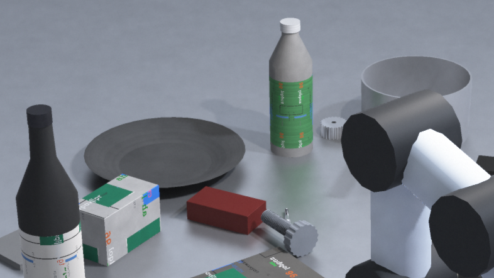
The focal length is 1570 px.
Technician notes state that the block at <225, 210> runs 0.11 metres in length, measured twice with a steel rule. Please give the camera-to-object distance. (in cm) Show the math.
Real size ≈ 11.0 cm (as stated)
Edges: (187, 200), (260, 218)
Apparent size = √((260 - 187)² + (218 - 200)²) = 75 px
Depth = focal length × real size / apparent size = 1570 × 11.0 / 75 = 230.3 cm
